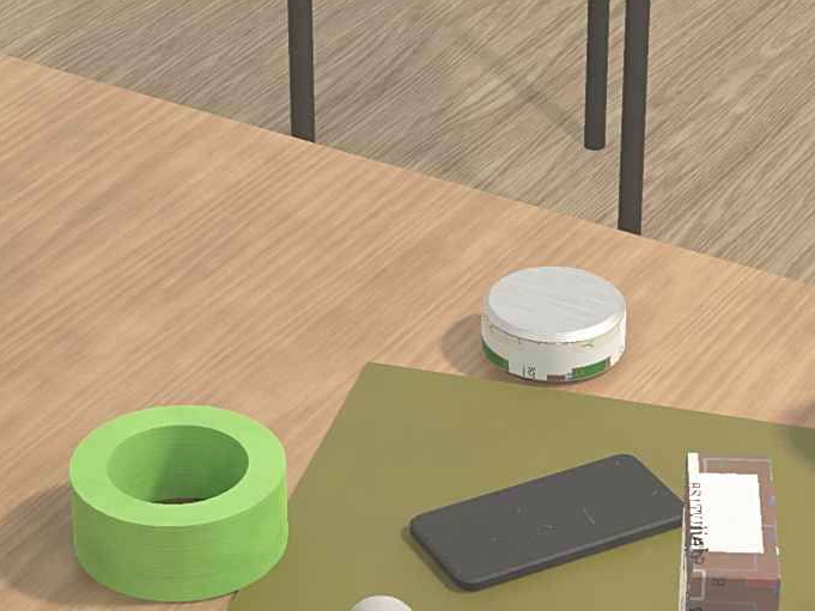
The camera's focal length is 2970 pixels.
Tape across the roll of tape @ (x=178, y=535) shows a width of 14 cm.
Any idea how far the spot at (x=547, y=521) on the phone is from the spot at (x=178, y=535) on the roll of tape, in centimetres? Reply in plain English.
I get 25 cm.
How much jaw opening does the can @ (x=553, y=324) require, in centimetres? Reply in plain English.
10 cm wide.
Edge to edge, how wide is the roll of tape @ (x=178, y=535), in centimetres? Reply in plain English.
14 cm wide.
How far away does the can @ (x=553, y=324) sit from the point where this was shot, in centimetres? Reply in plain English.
The depth is 214 cm.
